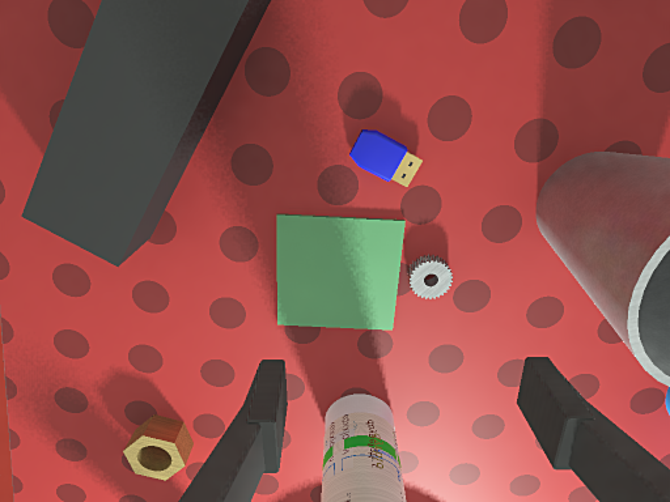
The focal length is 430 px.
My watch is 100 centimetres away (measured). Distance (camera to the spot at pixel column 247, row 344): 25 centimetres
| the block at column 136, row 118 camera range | 16.7 centimetres. |
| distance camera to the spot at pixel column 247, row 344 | 25 centimetres. |
